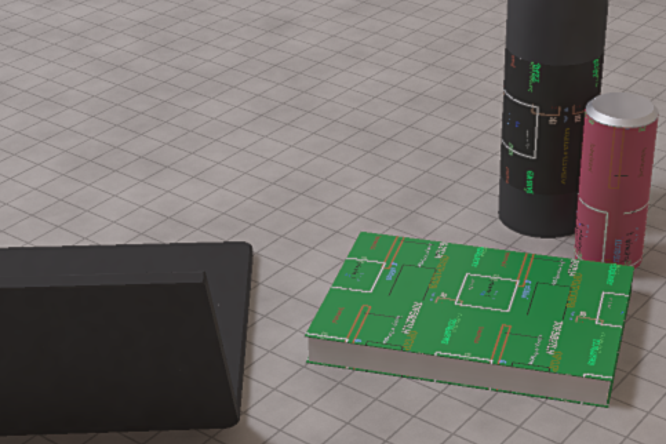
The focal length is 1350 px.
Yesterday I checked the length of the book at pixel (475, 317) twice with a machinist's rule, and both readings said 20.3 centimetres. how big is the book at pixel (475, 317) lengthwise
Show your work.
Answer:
Physical span ~ 20.3 cm (given)
There's nothing to calculate: the length is 20.3 cm.
